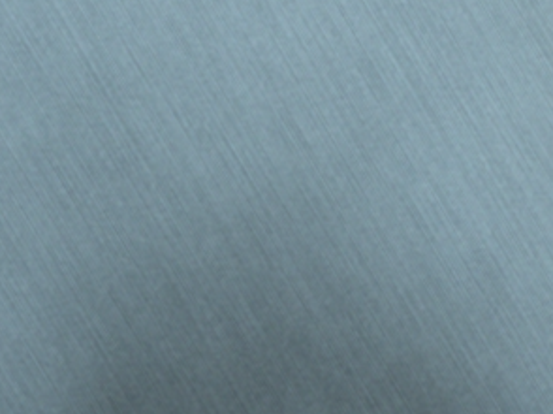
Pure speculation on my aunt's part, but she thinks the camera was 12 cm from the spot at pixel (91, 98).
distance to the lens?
Roughly 15 cm
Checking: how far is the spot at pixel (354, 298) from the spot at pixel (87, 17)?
Roughly 7 cm
